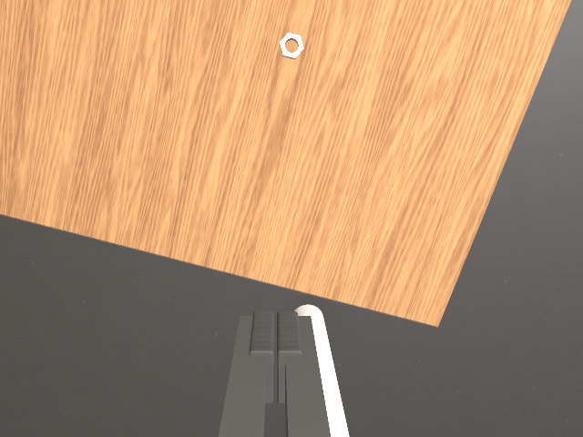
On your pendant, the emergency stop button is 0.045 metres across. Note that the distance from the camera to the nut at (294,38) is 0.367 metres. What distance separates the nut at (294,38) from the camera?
0.367 metres
